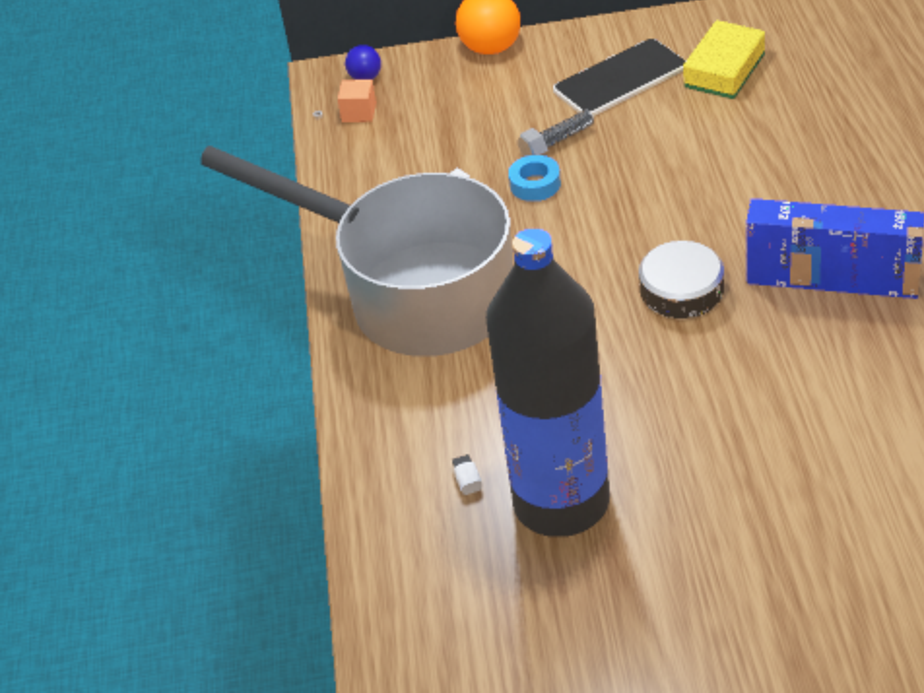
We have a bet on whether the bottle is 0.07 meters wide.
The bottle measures 0.08 meters across.
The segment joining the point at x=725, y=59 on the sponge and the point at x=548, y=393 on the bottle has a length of 0.69 meters.
